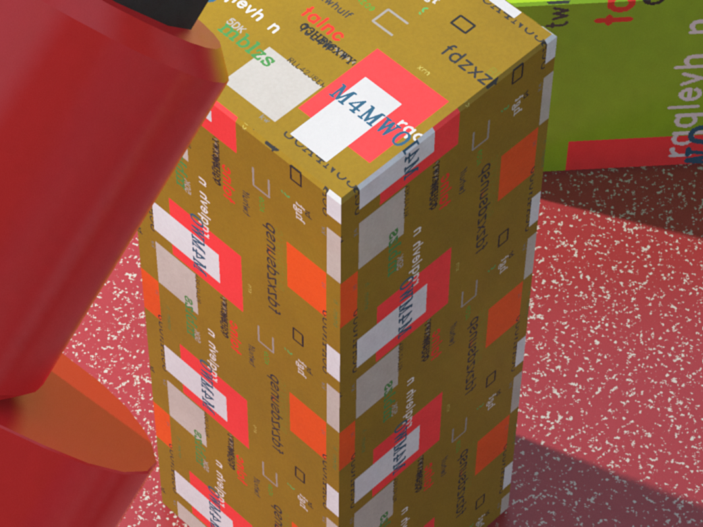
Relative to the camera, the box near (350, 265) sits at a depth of 56.4 cm.
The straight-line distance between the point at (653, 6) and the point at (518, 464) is 13.4 cm.
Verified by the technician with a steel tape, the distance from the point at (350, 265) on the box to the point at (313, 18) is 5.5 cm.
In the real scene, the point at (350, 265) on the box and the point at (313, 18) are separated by 5.5 cm, point to point.
